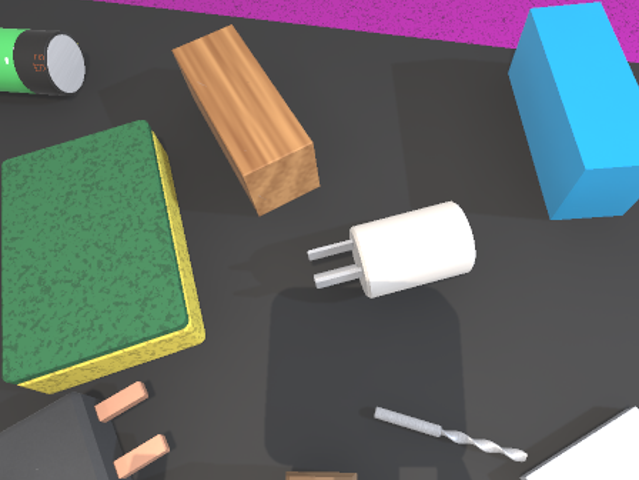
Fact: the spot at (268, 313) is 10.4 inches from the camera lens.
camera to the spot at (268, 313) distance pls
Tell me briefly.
Measured from the camera, the spot at (268, 313) is 10.4 inches away.
